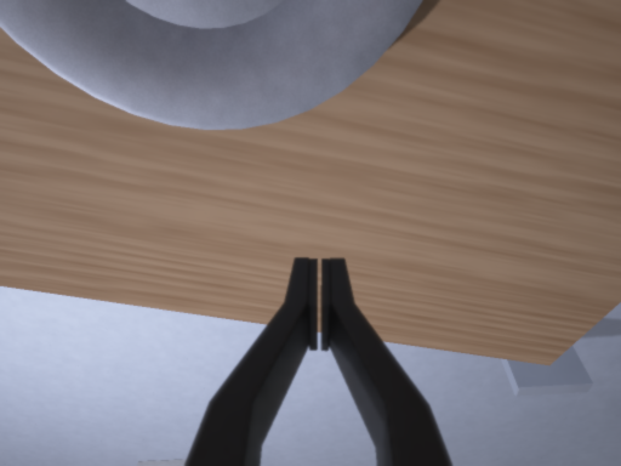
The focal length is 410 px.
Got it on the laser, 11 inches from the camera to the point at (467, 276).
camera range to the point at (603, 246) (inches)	10.3
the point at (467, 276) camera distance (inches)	11
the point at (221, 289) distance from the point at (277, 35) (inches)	6.9
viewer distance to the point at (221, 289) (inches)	11.4
